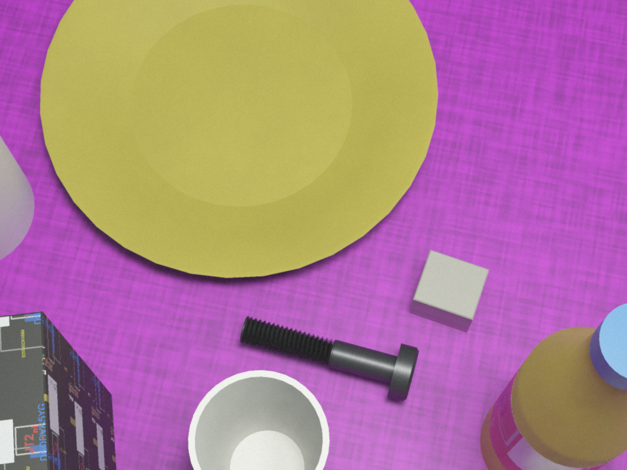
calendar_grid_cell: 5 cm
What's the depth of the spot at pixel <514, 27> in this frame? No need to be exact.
74 cm
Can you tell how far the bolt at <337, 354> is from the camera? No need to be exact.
65 cm
